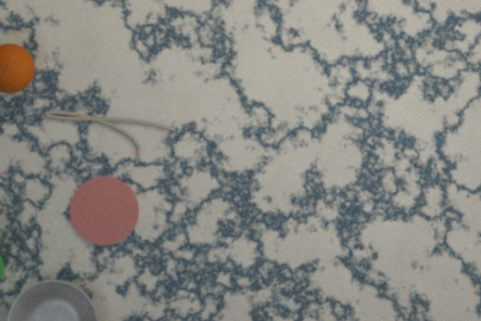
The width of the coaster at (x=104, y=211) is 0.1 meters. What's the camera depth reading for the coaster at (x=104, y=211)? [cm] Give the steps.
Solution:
Real size = 10.0 cm (your figure)
Endpoints: (73, 226), (135, 195)
Size in the image = sqrt((135 - 73)^2 + (226 - 195)^2) = 69 px
Focal length ≈ 1580 px
Distance = focal length * real size / size in the image = 1580 * 10.0 / 69 = 229.0 cm
